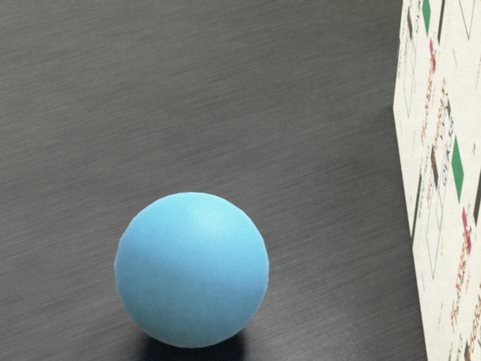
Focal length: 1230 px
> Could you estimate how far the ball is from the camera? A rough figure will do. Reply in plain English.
20 inches from the camera.
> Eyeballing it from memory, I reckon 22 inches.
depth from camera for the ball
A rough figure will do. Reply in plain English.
It's roughly 20 inches from the lens.
